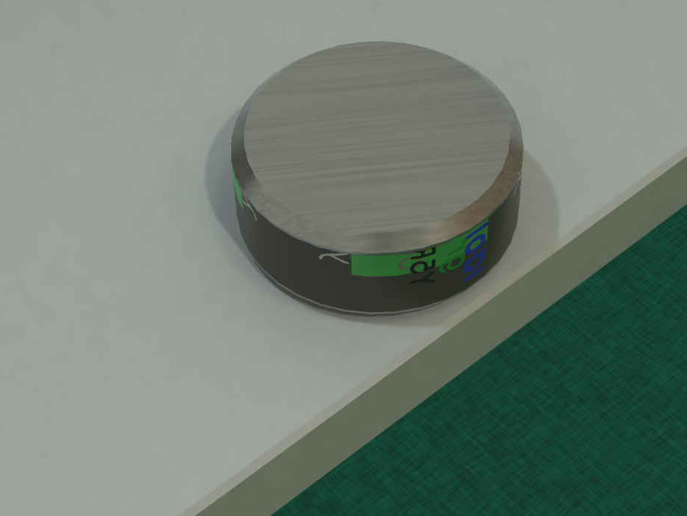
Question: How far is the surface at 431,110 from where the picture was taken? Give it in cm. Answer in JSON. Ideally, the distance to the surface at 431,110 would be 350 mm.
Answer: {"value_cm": 52}

